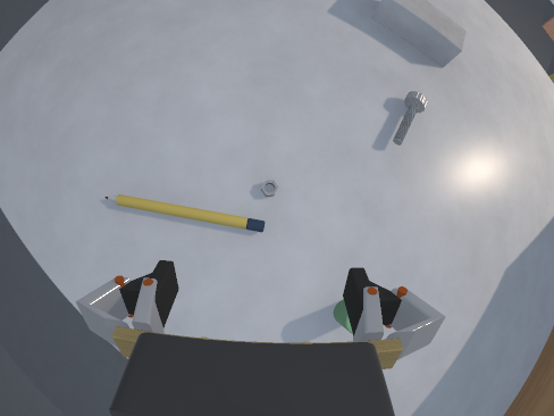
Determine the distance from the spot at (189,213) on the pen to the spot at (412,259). 21.4 cm.
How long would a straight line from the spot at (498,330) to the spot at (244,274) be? 33.2 cm.
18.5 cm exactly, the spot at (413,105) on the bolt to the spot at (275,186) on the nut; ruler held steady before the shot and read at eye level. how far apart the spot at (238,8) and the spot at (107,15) 18.2 cm.
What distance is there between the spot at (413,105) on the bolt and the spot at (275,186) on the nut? 18.5 cm.
